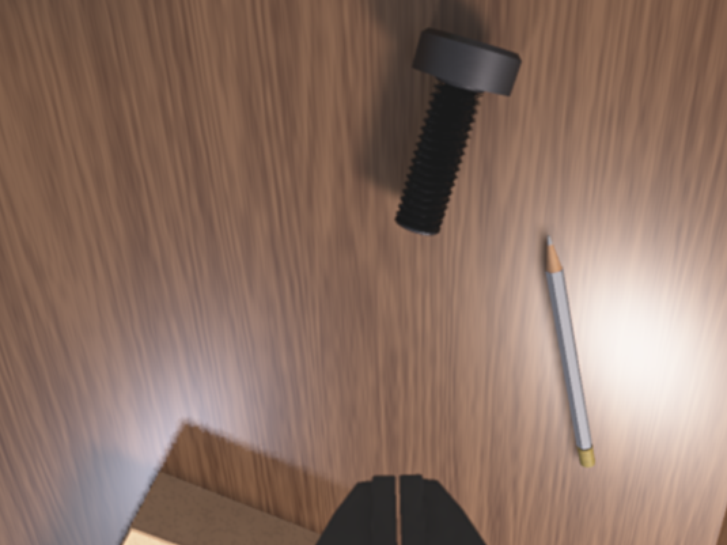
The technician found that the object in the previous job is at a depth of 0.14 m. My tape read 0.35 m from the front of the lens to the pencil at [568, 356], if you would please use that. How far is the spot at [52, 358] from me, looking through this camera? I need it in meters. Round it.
0.37
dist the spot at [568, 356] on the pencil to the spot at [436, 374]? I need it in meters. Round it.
0.09
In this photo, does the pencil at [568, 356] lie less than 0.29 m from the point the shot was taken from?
No
